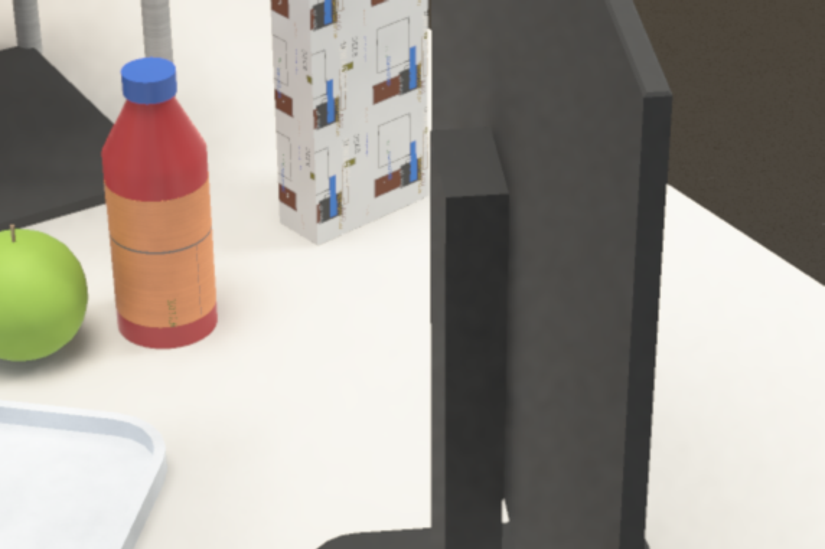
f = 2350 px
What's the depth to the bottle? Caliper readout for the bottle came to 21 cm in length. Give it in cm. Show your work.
True span = 21.0 cm (your figure)
Edges: (148, 57), (167, 348)
Span in pixels = √((167 - 148)² + (348 - 57)²) = 292 px
Distance from the camera = focal length × true span / span in pixels = 2350 × 21.0 / 292 = 169.0 cm
